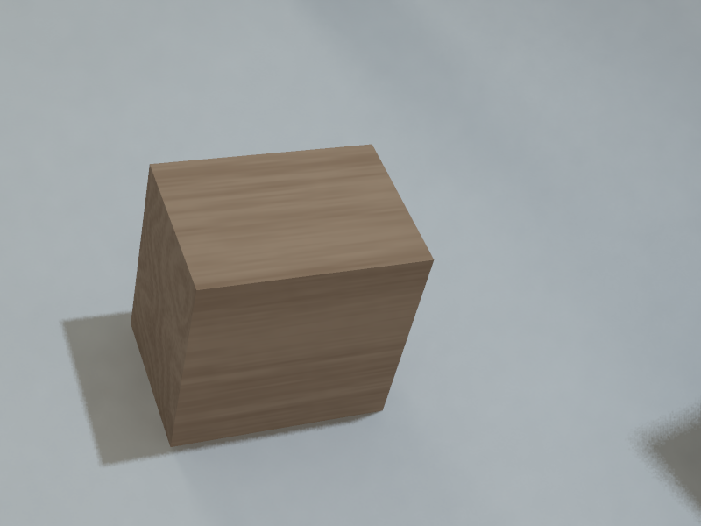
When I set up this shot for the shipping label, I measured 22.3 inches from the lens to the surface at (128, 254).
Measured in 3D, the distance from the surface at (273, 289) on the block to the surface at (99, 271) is 5.1 inches.
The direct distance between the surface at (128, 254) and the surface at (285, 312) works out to 5 inches.
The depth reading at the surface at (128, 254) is 22.3 inches.
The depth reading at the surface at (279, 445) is 20.1 inches.
